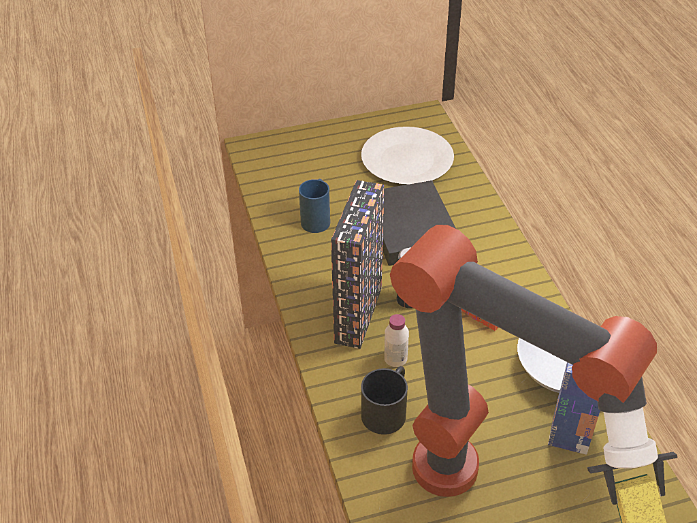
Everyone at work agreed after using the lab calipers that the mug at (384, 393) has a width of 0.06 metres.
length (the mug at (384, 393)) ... 0.09 metres.
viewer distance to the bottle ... 1.28 metres.
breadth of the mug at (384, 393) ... 0.06 metres.
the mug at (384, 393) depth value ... 1.28 metres.
